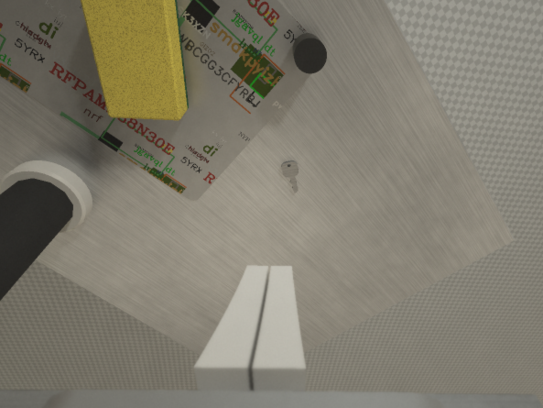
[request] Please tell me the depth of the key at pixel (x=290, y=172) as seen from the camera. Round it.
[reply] 0.42 m
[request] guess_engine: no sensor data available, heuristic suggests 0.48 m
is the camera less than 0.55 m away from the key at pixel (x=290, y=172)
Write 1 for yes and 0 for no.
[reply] 1
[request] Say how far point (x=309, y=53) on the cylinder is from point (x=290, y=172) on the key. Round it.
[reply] 0.14 m
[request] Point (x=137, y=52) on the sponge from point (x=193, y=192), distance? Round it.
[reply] 0.17 m
